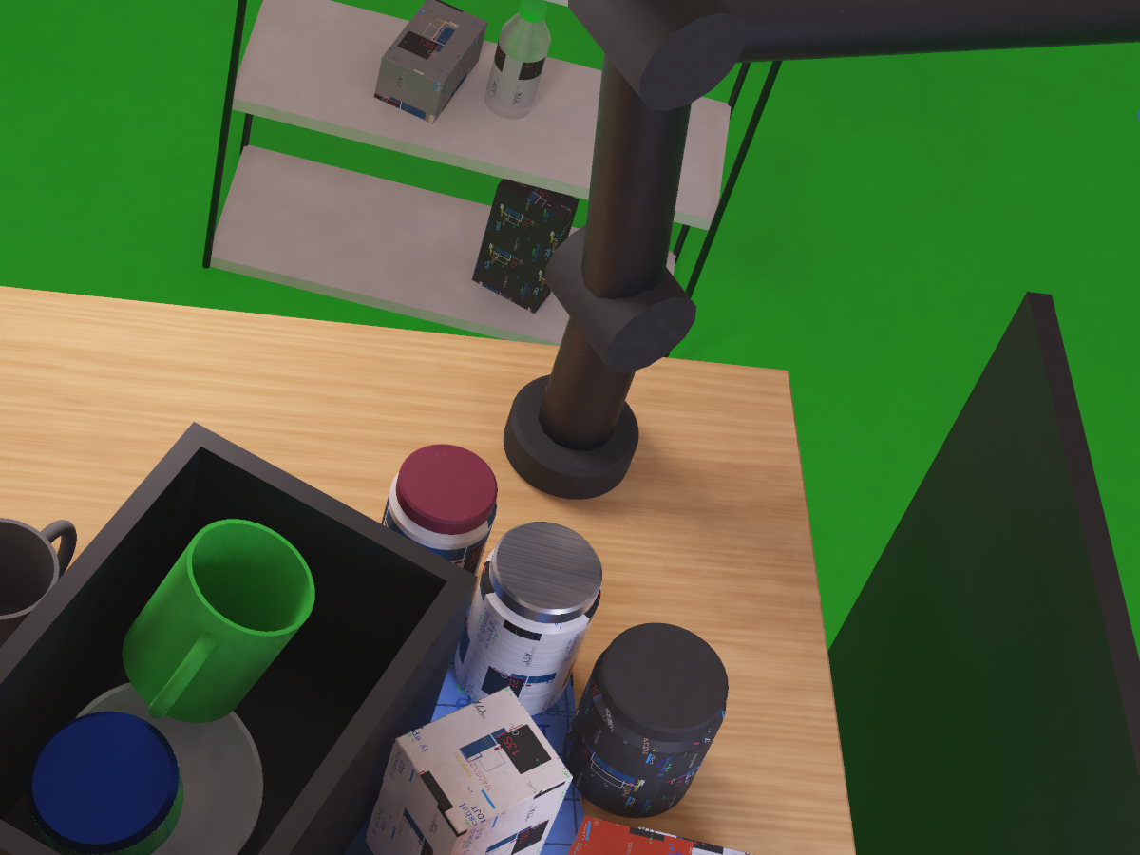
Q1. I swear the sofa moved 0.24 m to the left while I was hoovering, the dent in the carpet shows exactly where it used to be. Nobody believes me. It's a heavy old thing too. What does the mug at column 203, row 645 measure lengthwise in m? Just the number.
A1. 0.12

